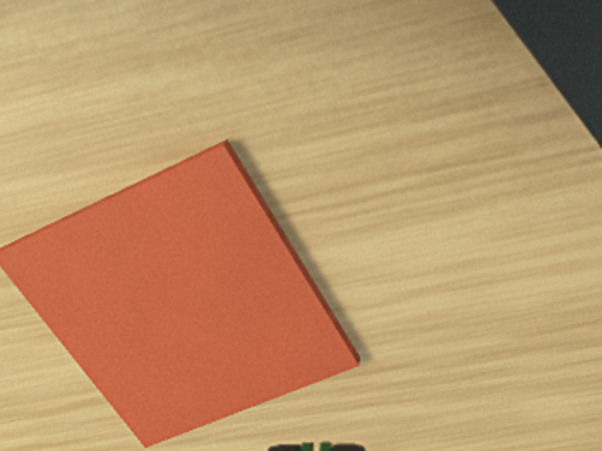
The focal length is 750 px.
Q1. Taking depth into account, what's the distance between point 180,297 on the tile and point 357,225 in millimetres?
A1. 48 millimeters

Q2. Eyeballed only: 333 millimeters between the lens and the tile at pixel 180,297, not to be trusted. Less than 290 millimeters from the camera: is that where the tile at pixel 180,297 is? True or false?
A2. True

